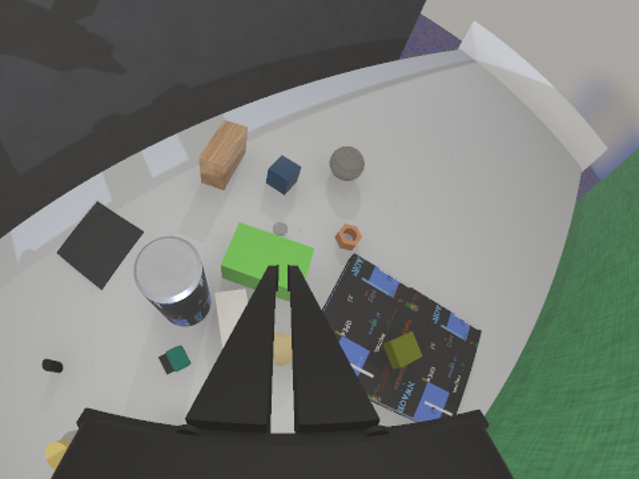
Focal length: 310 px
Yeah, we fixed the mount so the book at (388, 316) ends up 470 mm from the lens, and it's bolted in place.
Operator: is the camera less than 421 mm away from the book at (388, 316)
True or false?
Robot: false
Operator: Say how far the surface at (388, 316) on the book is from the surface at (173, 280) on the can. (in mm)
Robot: 323
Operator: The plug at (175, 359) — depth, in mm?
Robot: 373
